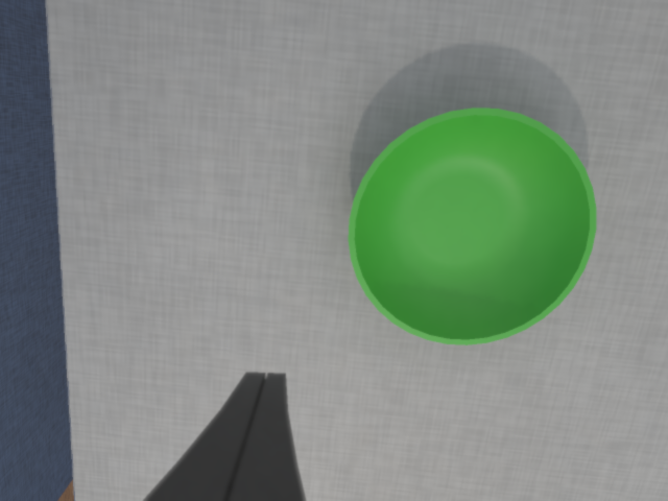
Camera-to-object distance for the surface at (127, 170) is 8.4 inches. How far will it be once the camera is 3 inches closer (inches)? 5.4 inches.
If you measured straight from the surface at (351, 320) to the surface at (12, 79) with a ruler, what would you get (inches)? Roughly 21 inches.
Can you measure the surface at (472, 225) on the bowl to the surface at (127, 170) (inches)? Roughly 5.9 inches.
